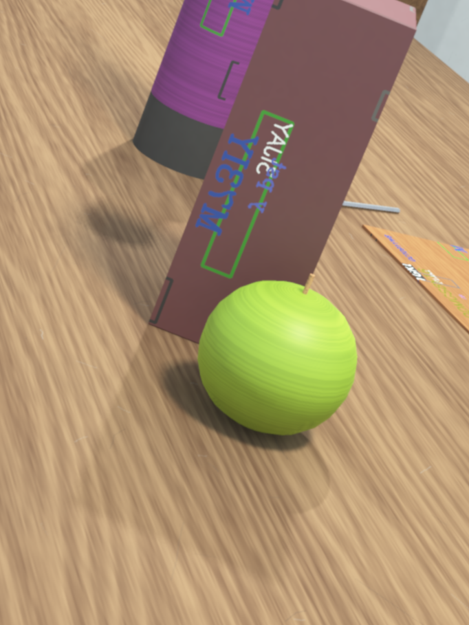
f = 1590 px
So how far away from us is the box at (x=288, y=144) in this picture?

81.6 centimetres

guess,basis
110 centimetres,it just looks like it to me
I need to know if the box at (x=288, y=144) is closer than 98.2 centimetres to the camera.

Yes

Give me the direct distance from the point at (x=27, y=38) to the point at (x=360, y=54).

58.1 centimetres

